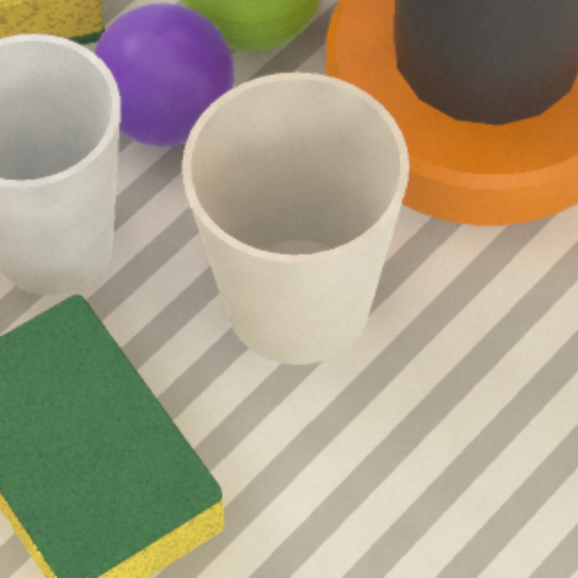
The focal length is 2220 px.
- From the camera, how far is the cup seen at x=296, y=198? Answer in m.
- About 0.857 meters.
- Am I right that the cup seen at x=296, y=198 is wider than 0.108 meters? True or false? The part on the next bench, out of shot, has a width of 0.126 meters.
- False.
